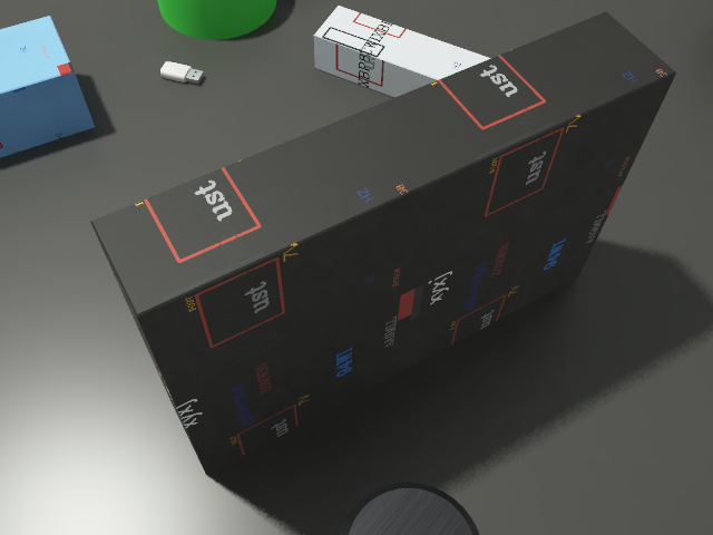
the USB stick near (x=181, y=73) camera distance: 66.7 cm
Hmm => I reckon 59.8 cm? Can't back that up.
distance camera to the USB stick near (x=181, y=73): 66.7 cm
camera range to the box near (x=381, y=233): 36.8 cm
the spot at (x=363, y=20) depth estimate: 66.6 cm
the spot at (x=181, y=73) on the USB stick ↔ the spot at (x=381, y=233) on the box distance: 37.3 cm
